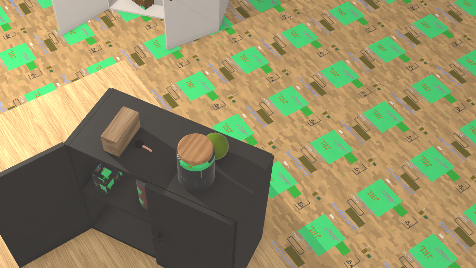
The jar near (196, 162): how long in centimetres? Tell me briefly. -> Probably 14 centimetres.
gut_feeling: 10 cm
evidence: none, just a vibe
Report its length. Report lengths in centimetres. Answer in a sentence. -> I'd put the jar near (196, 162) at 14 centimetres.
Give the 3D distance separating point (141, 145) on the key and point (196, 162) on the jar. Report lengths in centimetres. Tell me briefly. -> approx 23 centimetres
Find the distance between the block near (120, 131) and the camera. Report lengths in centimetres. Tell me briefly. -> Close to 149 centimetres.
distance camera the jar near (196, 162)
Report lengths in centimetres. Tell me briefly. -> 137 centimetres, roughly.
